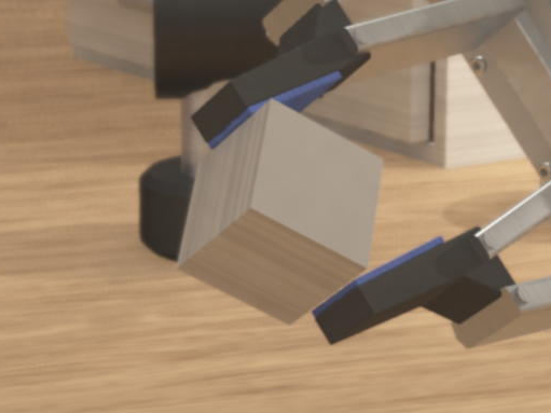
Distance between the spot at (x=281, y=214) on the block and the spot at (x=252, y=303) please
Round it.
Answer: approx. 3 centimetres
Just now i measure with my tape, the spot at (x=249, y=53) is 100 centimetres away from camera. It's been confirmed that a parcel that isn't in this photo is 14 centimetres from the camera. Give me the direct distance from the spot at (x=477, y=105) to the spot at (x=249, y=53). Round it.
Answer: approx. 26 centimetres
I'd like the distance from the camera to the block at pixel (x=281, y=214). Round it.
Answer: approx. 51 centimetres
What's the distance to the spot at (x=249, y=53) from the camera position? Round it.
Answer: 100 centimetres
